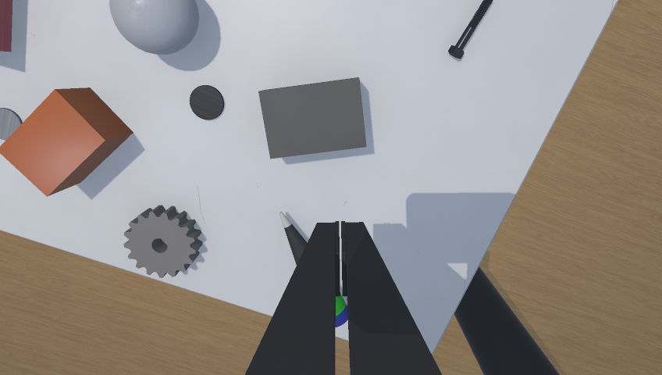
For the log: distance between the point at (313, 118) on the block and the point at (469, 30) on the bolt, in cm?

~10.1 centimetres.

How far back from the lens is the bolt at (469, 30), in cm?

~21.3 centimetres.

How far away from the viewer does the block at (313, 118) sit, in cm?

~21.2 centimetres.

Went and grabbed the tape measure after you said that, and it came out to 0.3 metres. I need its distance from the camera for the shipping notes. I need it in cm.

30 centimetres.

